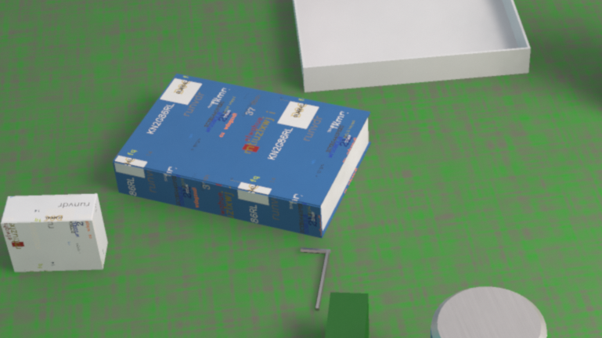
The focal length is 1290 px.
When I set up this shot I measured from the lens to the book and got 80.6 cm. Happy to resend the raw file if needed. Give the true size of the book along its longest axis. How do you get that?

Depth = 80.6 cm (as stated)
Edges: (137, 128), (353, 176)
Size in pixels = √((353 − 137)² + (176 − 128)²) = 221 px
Physical size = depth × size in pixels ÷ focal length = 80.6 × 221 ÷ 1290 = 13.8 cm
